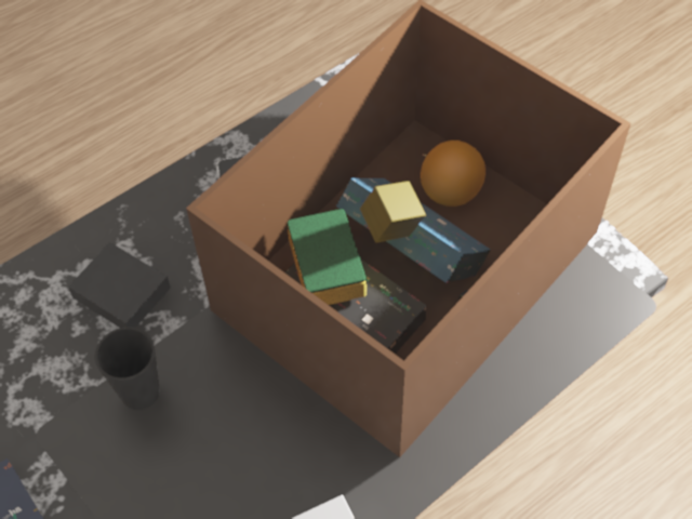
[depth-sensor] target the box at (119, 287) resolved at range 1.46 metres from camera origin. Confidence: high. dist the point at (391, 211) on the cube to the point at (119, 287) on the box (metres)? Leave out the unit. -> 0.37
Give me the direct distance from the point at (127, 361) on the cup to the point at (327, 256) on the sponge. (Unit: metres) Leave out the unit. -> 0.28
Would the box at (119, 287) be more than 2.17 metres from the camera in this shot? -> No
